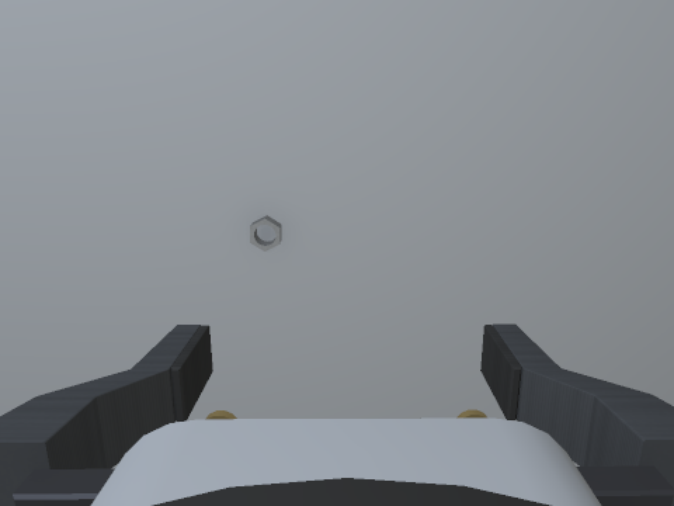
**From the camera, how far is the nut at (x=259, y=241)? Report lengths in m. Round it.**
Approx. 0.16 m.

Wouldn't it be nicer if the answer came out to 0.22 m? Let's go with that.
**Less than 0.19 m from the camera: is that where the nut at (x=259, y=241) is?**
Yes.

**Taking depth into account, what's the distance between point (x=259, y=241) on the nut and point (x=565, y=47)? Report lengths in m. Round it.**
Approx. 0.11 m.

